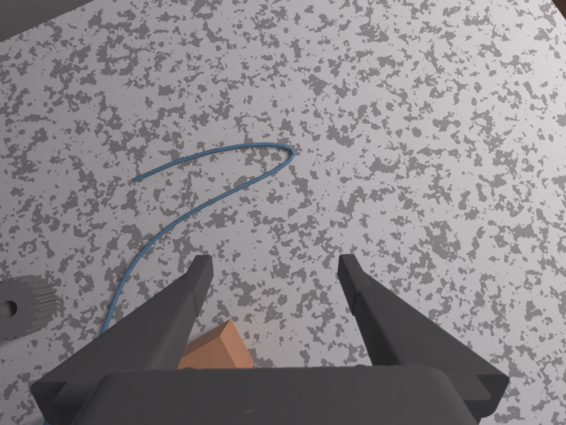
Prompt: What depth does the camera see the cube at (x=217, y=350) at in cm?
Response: about 20.9 cm

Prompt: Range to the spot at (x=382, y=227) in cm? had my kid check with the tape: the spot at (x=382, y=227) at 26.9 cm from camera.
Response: 26.9 cm

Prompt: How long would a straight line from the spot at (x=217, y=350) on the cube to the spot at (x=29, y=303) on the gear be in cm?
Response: about 18.2 cm

